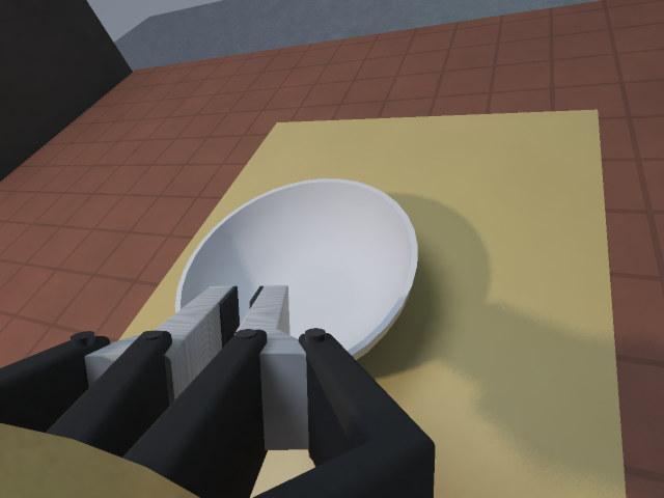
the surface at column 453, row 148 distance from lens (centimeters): 29.9
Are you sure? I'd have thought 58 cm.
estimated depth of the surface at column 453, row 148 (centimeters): 29.9
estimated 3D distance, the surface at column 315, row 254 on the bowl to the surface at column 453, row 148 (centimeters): 13.9
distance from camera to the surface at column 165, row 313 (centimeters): 26.5
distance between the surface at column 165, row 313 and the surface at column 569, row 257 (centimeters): 25.3
